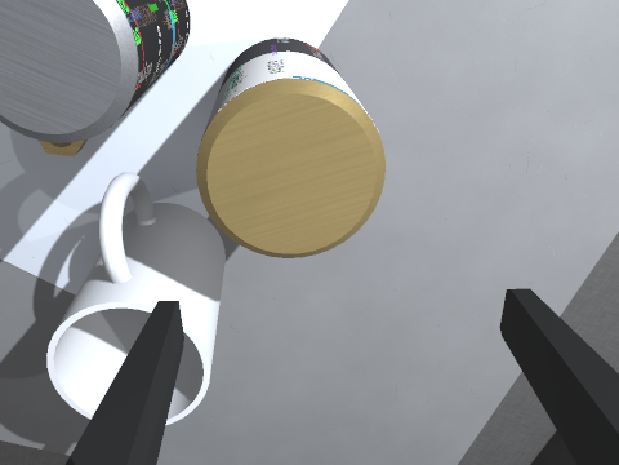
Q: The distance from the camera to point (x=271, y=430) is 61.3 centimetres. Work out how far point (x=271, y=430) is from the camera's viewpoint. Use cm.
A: 61.3 centimeters
